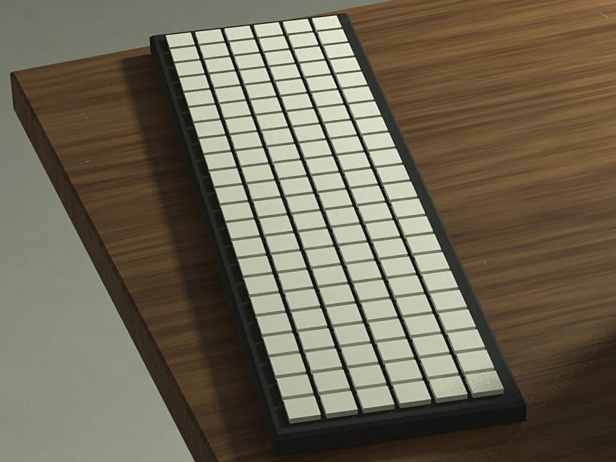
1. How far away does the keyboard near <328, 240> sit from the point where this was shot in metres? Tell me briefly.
1.41 metres from the camera.
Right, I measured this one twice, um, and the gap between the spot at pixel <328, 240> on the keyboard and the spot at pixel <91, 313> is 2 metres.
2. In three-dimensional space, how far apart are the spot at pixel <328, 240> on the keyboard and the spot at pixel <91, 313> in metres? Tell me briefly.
2 metres
